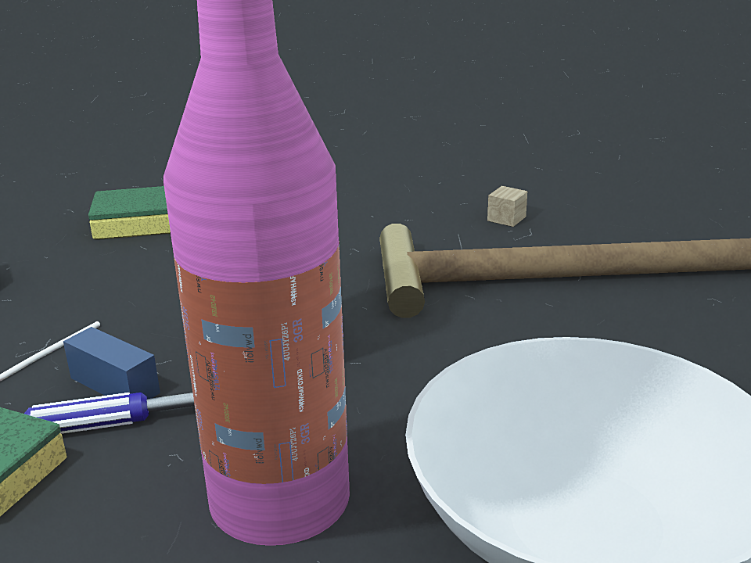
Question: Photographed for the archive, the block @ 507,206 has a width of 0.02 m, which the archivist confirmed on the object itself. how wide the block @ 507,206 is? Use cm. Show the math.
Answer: Real size = 2.0 cm (from the question)
So the width is 2.0 cm.
